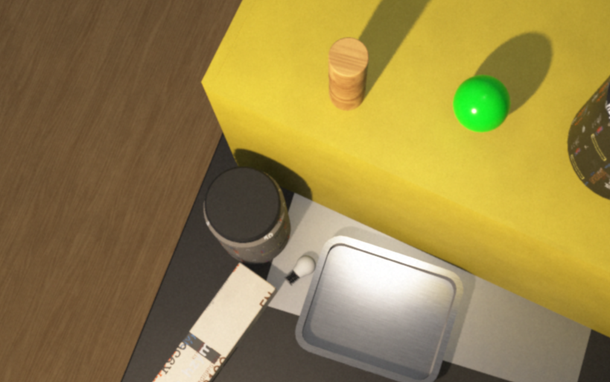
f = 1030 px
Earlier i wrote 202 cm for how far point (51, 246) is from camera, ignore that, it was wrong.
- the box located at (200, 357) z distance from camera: 100 cm
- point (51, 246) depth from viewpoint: 187 cm
